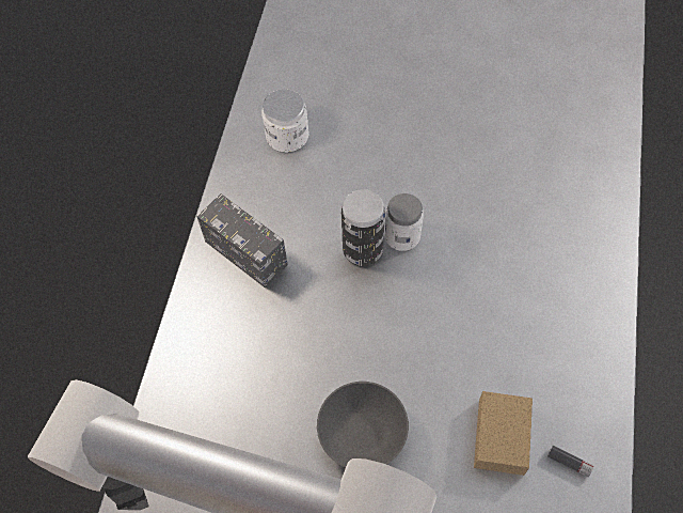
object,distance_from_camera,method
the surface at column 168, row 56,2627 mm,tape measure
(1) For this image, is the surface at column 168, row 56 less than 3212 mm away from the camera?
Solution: Yes.
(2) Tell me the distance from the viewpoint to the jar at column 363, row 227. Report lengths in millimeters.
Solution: 1211 mm.
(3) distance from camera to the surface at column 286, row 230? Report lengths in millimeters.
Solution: 1353 mm.
